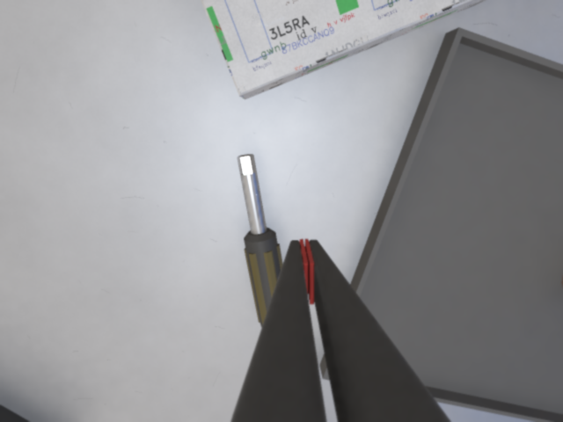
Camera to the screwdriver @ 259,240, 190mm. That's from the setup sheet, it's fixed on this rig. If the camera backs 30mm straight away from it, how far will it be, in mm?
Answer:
220
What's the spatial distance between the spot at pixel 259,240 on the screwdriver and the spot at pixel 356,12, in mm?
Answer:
119
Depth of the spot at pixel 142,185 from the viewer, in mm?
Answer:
197
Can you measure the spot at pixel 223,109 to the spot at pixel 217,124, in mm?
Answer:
9
